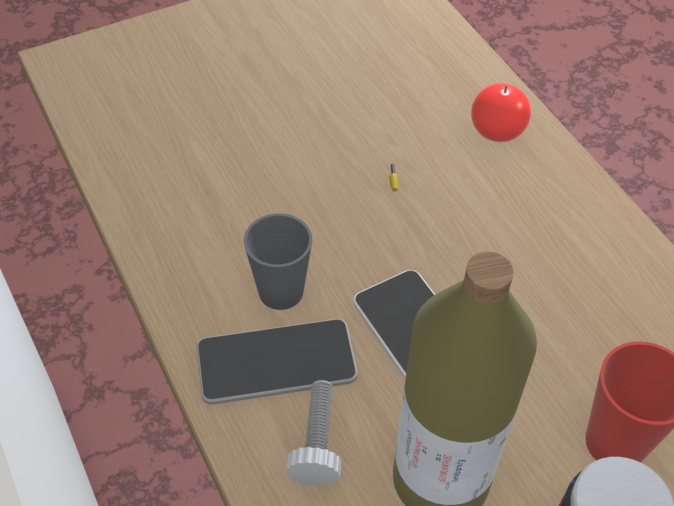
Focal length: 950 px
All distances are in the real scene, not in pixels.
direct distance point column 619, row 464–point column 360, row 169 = 18.6 inches
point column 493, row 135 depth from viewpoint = 42.6 inches
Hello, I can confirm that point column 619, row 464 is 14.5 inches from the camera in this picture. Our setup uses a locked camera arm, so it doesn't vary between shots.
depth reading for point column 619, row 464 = 14.5 inches
